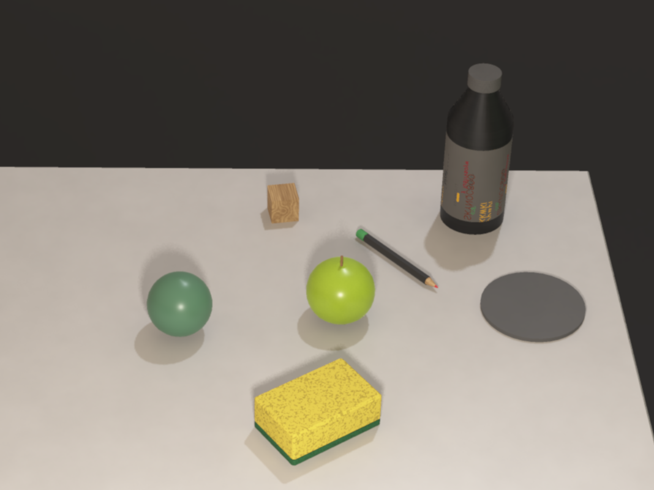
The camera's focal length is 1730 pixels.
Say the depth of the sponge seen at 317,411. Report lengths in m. about 1.38 m
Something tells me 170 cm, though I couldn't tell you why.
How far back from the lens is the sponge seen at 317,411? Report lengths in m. about 1.38 m
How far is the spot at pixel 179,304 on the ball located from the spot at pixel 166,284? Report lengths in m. about 0.02 m
